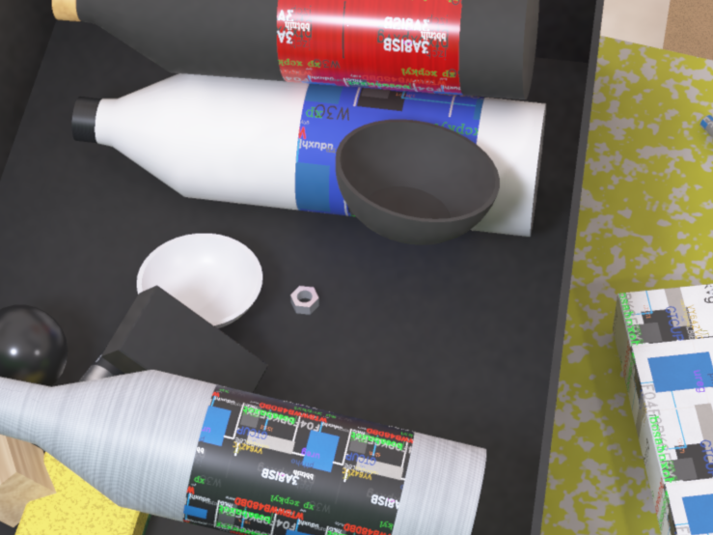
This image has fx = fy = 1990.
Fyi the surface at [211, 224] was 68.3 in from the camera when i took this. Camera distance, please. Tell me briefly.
Using the given value, 68.3 in.
